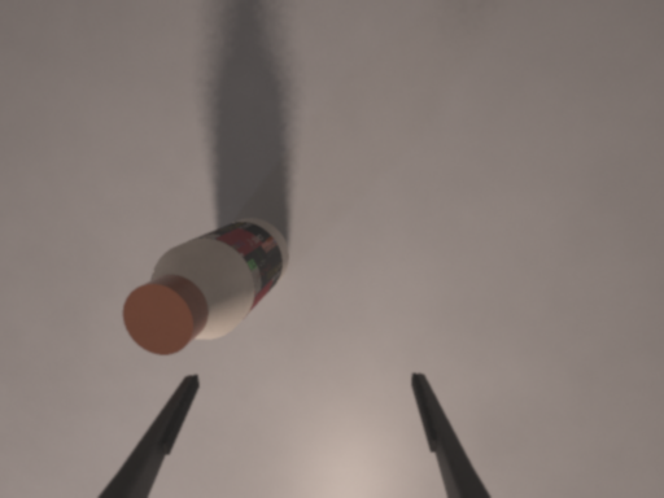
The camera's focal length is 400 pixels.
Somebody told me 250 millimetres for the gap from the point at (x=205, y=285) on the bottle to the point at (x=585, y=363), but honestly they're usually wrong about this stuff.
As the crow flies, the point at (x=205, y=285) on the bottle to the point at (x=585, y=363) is 226 millimetres.
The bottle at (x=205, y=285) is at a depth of 170 millimetres.
